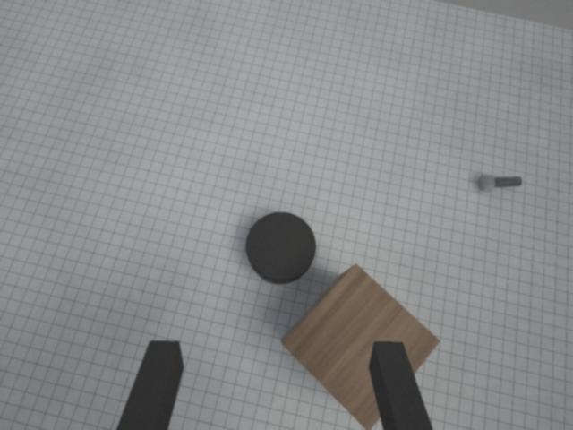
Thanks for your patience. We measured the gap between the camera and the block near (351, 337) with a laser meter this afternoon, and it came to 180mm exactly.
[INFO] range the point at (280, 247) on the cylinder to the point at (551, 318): 182mm
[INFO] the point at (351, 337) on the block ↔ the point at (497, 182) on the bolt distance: 159mm
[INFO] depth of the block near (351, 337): 180mm
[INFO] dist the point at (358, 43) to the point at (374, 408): 258mm
